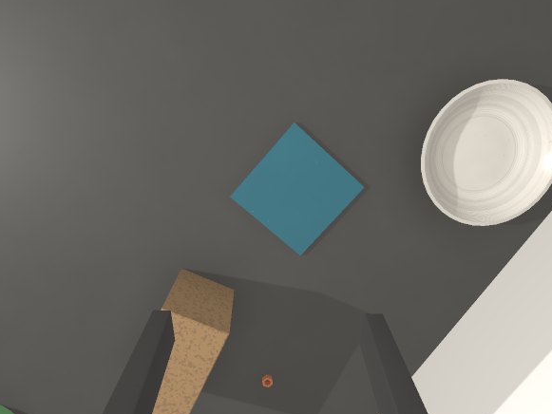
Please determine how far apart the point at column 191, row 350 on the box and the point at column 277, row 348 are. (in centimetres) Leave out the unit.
11.6

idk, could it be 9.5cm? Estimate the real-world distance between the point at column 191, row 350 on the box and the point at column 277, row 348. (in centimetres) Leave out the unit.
11.6

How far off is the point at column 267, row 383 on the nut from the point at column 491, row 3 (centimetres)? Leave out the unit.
39.2

